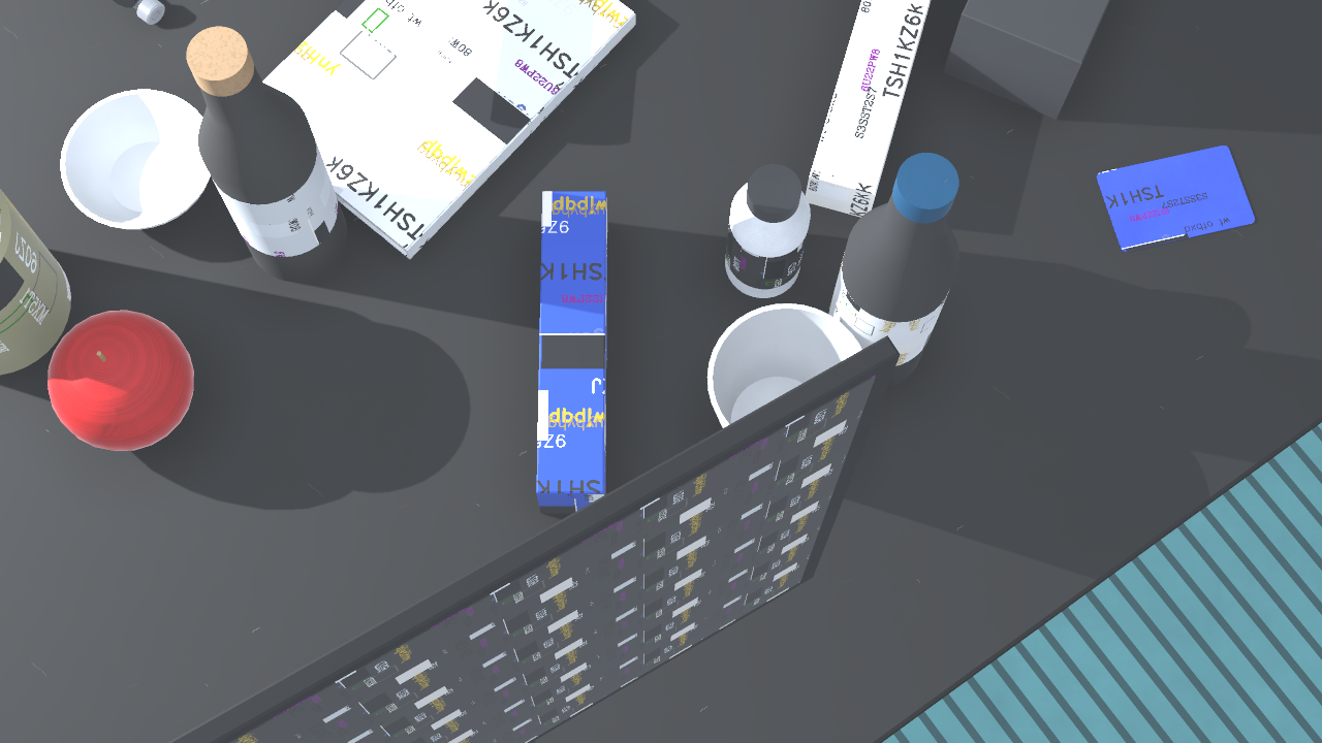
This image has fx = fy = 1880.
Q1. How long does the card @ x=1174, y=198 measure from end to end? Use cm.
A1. 8.5

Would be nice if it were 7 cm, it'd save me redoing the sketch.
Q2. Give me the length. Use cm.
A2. 8.5

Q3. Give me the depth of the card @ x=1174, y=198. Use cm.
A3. 115.7

